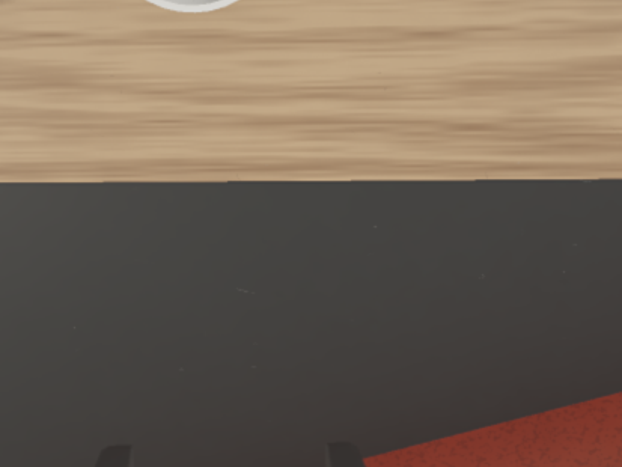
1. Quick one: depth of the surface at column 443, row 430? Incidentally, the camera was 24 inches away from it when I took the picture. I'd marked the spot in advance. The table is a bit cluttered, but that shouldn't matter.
Based on your figure, 24 inches.
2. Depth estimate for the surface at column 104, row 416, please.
The depth is 23 inches.
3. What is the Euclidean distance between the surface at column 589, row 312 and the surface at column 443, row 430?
Straight line: 5.9 inches.
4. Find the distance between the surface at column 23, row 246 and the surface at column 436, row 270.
Straight line: 11.3 inches.
